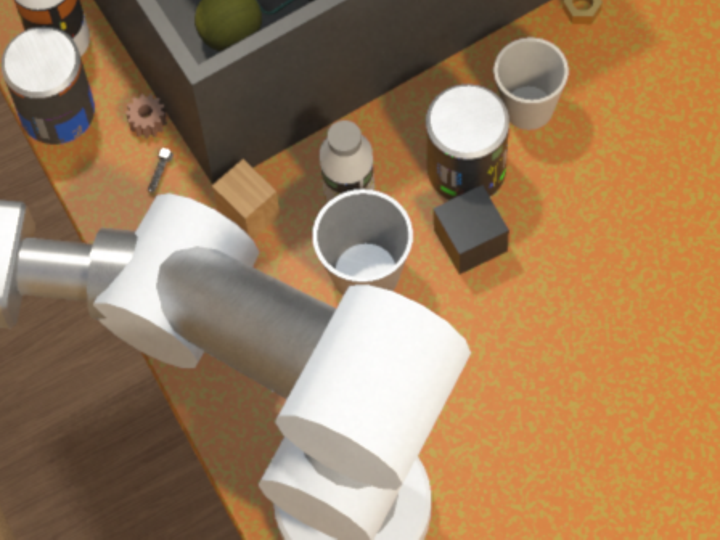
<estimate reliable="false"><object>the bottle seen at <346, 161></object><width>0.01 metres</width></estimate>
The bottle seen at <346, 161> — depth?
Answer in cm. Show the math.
Real size ≈ 4.6 cm
Endpoints: (320, 163), (371, 158)
Size in the image = √((371 − 320)² + (163 − 158)²) = 51 px
Focal length ≈ 2320 px
Distance from the camera = focal length × real size ÷ size in the image = 2320 × 4.6 ÷ 51 = 209.3 cm
